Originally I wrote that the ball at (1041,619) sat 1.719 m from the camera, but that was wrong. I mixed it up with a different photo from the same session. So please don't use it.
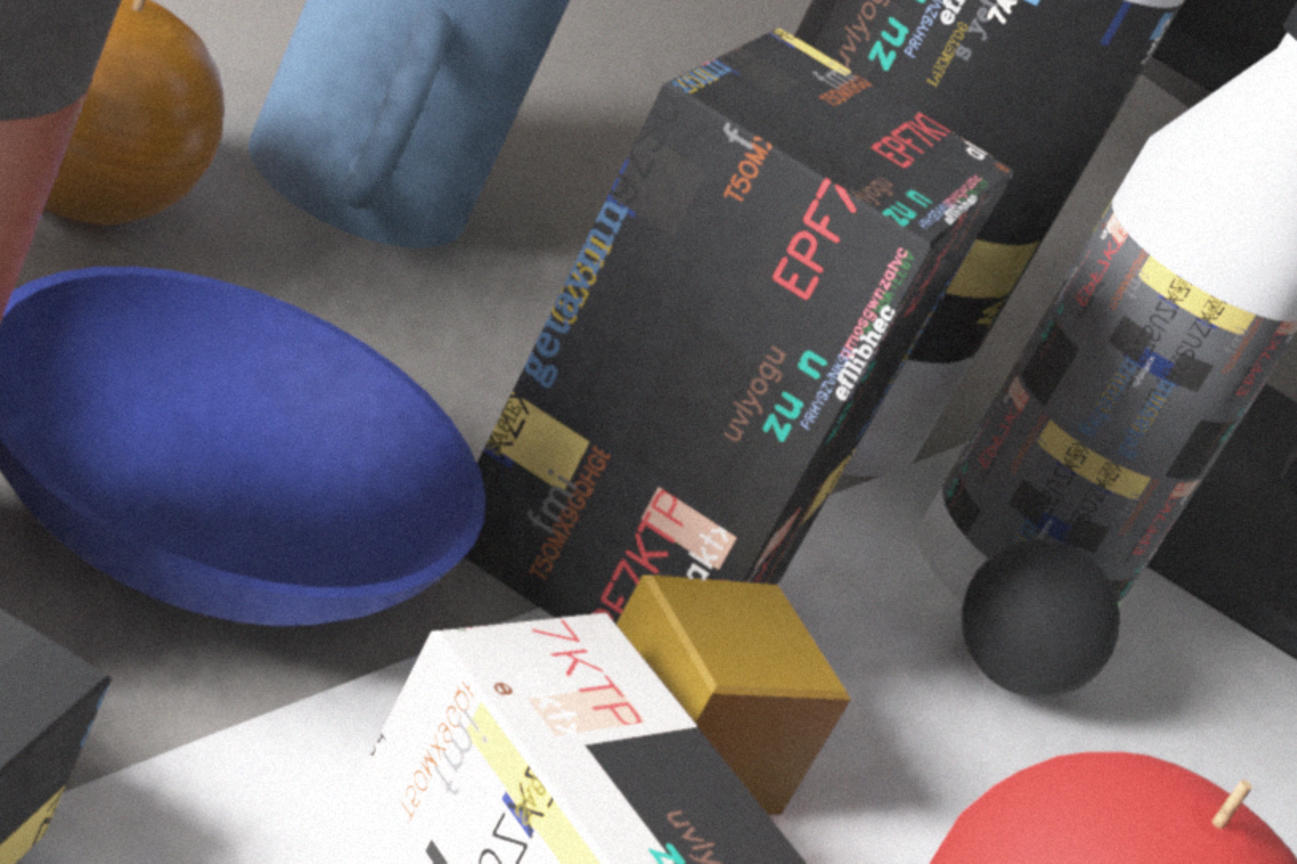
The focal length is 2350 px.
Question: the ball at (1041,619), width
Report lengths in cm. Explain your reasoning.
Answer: Distance from the camera ≈ 58.4 cm
Opposite edges: (961, 618), (1119, 618)
Apparent span = 1119 − 961 = 158 px
Actual span = distance from the camera × apparent span ÷ focal length = 58.4 × 158 ÷ 2350 = 3.9 cm
